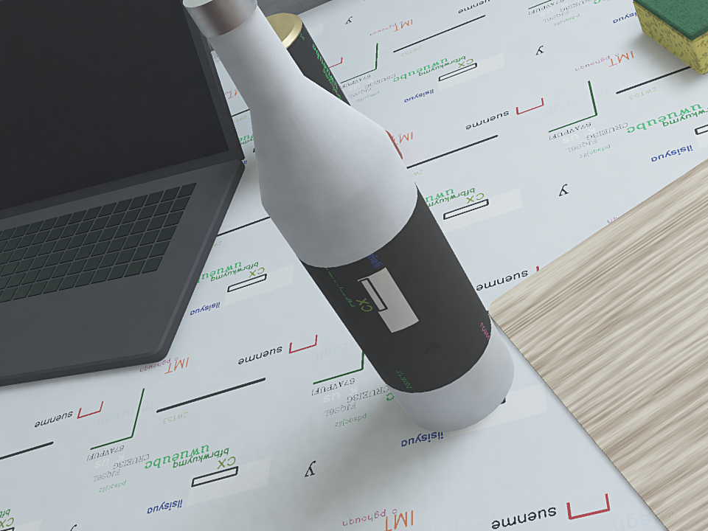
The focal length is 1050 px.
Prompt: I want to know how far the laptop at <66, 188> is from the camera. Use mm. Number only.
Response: 1053

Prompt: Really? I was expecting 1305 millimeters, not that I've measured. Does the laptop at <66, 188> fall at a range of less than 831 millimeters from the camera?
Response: no

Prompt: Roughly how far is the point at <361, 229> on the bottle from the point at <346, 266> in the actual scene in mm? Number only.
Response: 25

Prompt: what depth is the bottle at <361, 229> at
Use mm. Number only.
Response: 536

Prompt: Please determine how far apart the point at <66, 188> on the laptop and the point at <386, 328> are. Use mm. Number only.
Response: 574

